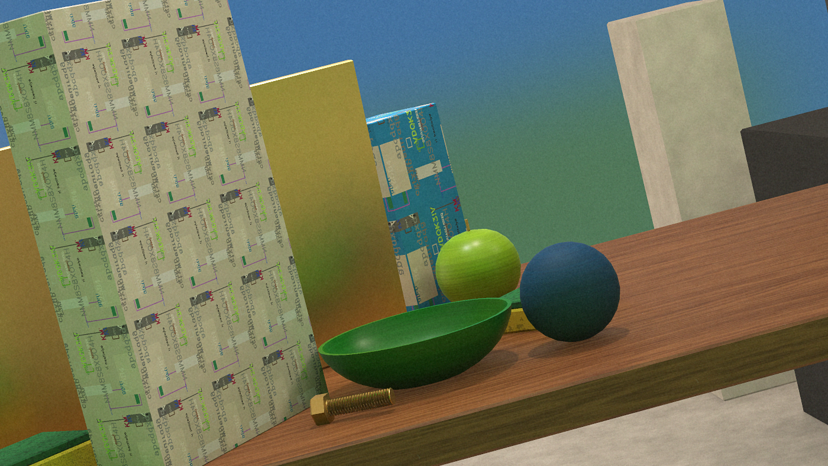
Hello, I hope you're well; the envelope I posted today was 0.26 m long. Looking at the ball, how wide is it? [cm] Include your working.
Distance ~ 127.5 cm
Opposite edges: (520, 291), (619, 291)
Size in the image = 619 - 520 = 99 px
Focal length ~ 1820 px
True size = distance * size in the image / focal length = 127.5 * 99 / 1820 = 6.9 cm
